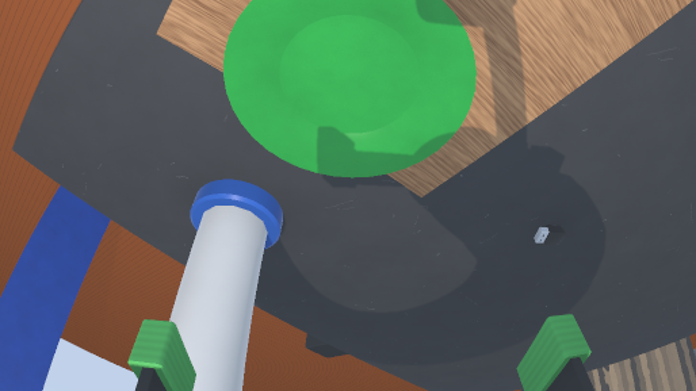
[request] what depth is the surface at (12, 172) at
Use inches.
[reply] 54.4
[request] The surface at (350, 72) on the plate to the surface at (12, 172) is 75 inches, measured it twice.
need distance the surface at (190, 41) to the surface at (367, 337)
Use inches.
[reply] 19.7
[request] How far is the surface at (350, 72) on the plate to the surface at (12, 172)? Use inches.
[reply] 75
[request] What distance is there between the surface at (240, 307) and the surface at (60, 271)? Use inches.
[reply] 41.7
